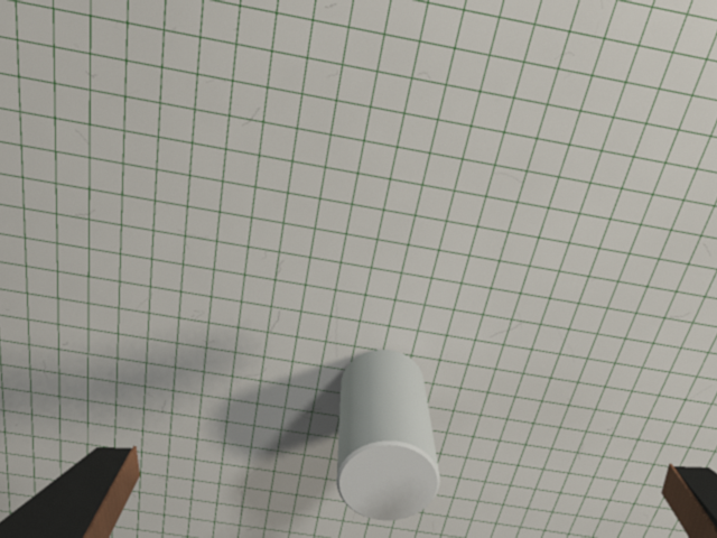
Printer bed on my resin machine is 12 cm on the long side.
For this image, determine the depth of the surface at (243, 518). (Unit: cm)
Close to 29.3 centimetres.
